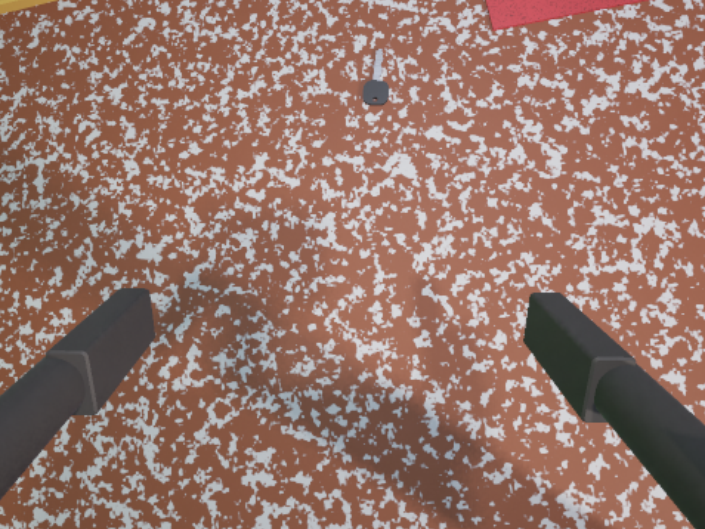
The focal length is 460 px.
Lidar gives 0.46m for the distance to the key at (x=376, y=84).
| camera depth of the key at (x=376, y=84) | 0.46m |
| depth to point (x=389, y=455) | 0.42m |
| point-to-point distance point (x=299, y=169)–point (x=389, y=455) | 0.28m |
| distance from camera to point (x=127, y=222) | 0.46m |
